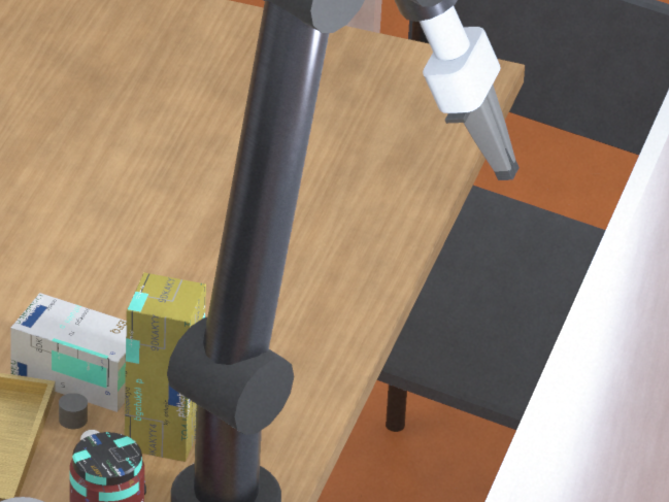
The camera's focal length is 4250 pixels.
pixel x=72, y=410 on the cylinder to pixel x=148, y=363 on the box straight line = 0.14 meters
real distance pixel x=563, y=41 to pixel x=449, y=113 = 1.03 meters
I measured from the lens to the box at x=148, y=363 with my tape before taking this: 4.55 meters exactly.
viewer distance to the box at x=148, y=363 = 4.55 meters
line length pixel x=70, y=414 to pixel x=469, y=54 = 0.59 meters
